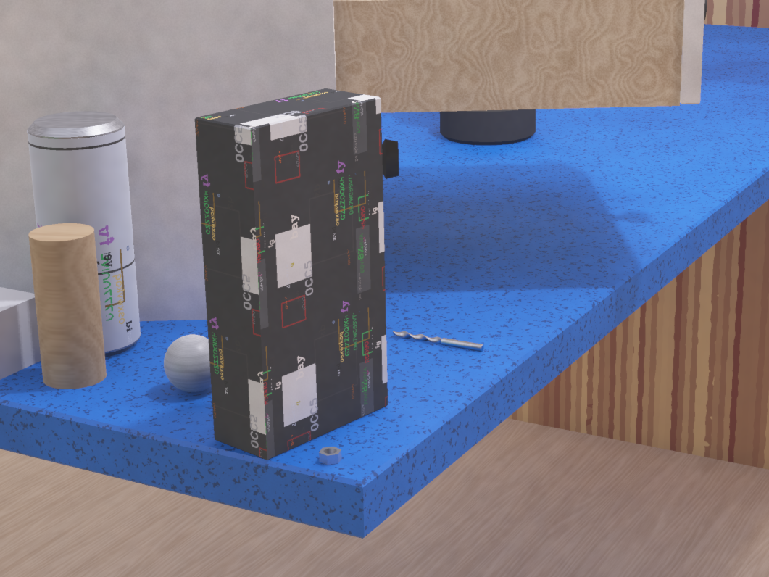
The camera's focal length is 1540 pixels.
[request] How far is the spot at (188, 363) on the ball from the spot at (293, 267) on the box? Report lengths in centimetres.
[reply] ~11.2 cm.
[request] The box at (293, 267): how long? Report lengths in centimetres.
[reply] ~16.9 cm.
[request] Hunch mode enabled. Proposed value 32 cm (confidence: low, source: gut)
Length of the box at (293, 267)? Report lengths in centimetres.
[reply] ~16.9 cm.
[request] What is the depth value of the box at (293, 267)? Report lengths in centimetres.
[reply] ~73 cm.
